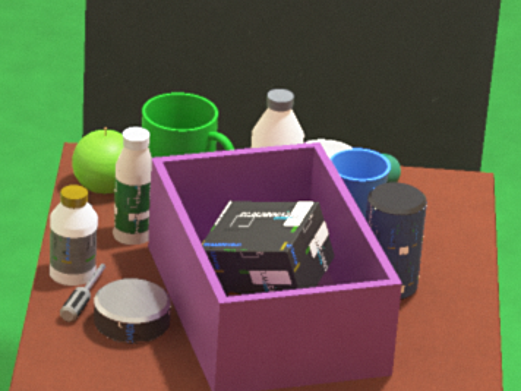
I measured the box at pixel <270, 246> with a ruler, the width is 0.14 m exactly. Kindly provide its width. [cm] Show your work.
True size = 14.0 cm (from the question)
So the width is 14.0 cm.
